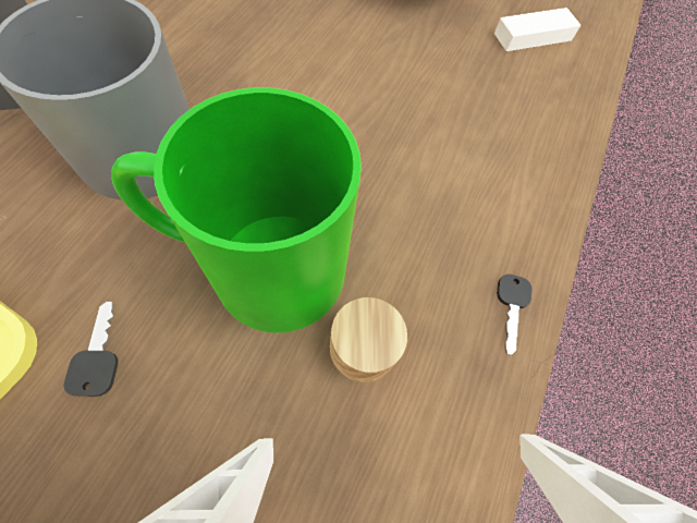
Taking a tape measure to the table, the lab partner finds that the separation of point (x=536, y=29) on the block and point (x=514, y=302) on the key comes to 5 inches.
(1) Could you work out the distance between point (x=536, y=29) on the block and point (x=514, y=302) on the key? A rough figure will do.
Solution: 5 inches, going by the figure you gave.
